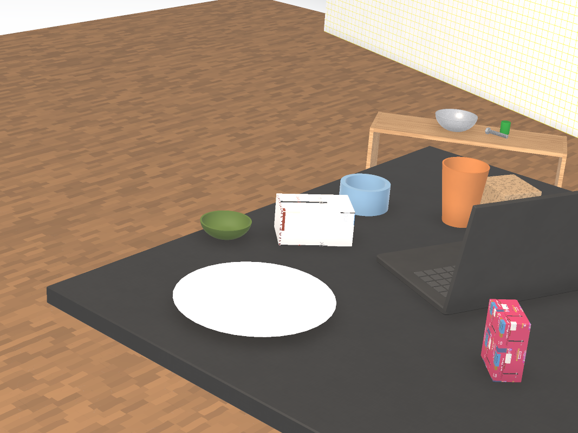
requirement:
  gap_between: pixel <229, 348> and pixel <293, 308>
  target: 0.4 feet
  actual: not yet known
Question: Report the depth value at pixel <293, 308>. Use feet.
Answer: roughly 5.5 feet

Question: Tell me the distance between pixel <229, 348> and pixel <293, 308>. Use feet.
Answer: roughly 0.5 feet

